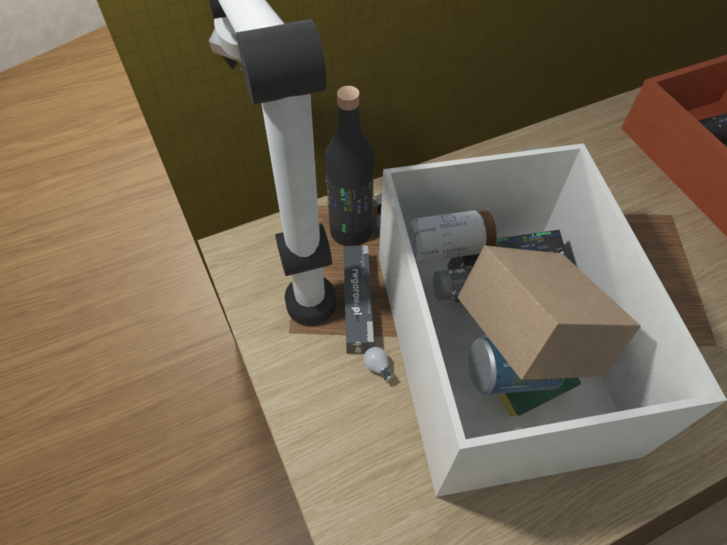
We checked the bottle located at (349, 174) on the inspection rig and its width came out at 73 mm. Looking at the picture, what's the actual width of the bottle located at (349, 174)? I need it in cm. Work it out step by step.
Real size ≈ 7.3 cm, as given
No estimate is needed, so the answer is 7.3 cm.
